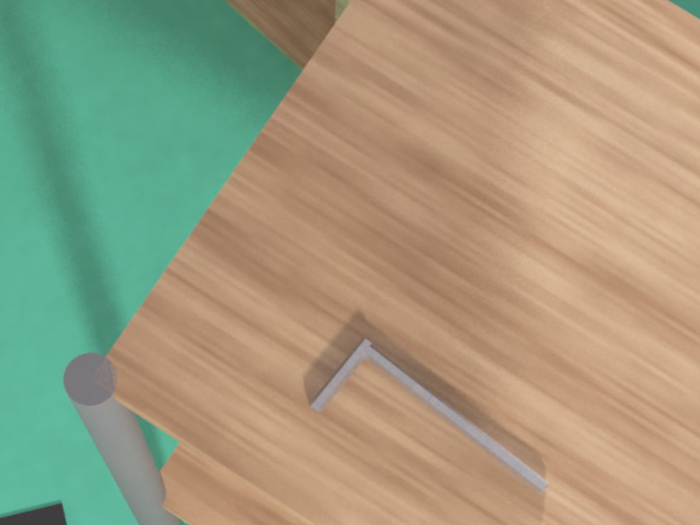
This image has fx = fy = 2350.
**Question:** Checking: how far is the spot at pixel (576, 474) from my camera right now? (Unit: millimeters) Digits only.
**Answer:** 826

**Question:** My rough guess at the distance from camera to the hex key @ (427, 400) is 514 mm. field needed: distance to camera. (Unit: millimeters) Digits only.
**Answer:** 826

